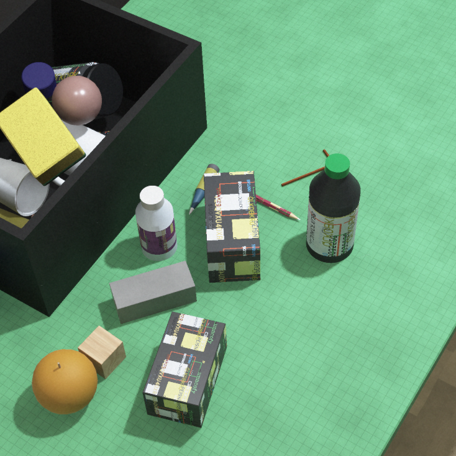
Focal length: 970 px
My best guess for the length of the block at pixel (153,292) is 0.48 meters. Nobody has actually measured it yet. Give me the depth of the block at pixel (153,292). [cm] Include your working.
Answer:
Real span ≈ 10.3 cm
Endpoints: (114, 303), (192, 280)
Apparent span = √((192 − 114)² + (303 − 280)²) = 81 px
Distance = focal length × real span / apparent span = 970 × 10.3 / 81 = 123.3 cm
